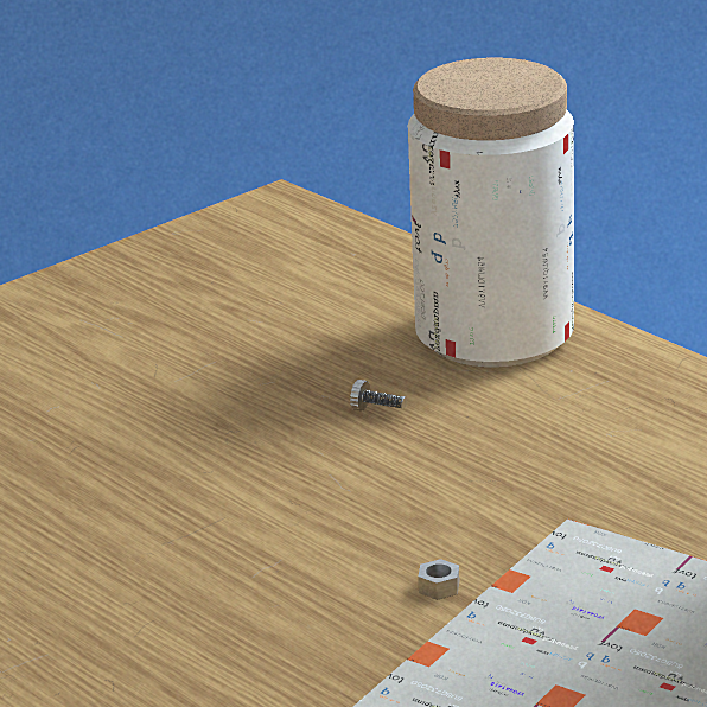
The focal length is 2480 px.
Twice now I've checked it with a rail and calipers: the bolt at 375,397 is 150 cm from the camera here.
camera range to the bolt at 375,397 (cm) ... 150
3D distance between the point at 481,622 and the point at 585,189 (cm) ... 287.6
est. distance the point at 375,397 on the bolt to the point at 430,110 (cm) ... 17.6
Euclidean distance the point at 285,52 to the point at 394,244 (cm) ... 305.2
